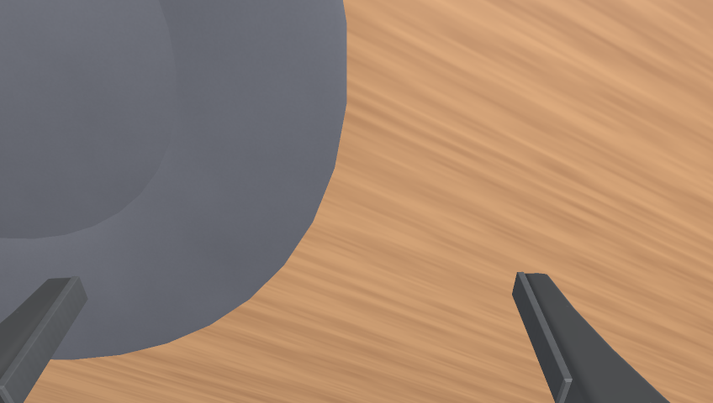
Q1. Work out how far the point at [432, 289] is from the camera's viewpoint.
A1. Depth: 215 mm.

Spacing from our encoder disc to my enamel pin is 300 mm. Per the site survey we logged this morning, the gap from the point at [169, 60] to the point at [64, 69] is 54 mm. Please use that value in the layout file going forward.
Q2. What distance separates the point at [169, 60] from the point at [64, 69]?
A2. I'll go with the given 54 mm.

